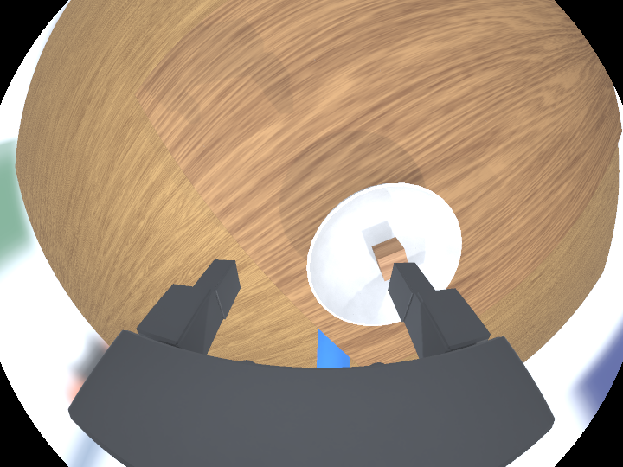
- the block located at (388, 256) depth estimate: 24 cm
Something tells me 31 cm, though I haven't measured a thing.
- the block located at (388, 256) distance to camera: 24 cm
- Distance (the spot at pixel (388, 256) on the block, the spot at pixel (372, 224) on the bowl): 5 cm
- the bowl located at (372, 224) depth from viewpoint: 27 cm
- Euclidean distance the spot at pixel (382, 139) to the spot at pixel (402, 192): 7 cm
